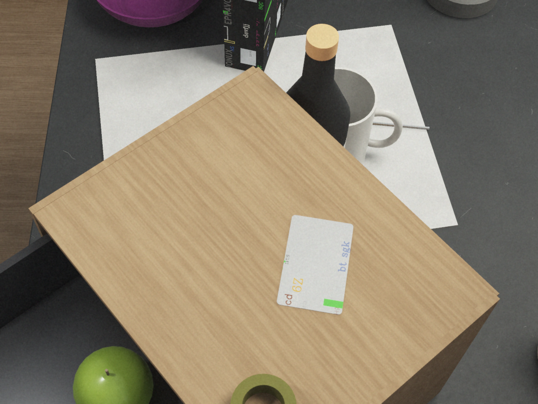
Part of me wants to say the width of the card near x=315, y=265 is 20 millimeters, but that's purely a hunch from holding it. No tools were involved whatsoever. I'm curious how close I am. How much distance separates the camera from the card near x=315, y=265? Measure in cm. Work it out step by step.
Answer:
Real size ≈ 5.4 cm
Opposite edges: (284, 259), (347, 269)
Apparent size = √((347 − 284)² + (269 − 259)²) = 64 px
Focal length ≈ 820 px
Distance from the camera = focal length × real size / apparent size = 820 × 5.4 / 64 = 69.2 cm
